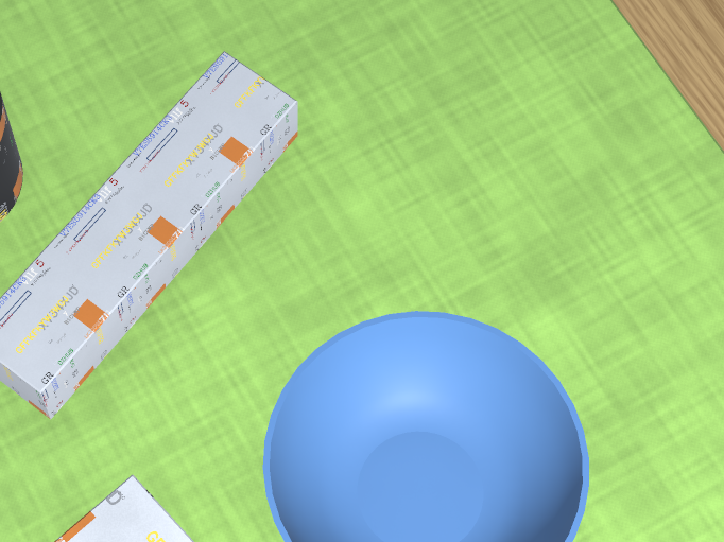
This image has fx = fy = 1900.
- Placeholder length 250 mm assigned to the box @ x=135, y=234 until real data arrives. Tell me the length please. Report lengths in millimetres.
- 199 mm
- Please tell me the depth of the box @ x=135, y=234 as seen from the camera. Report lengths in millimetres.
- 925 mm
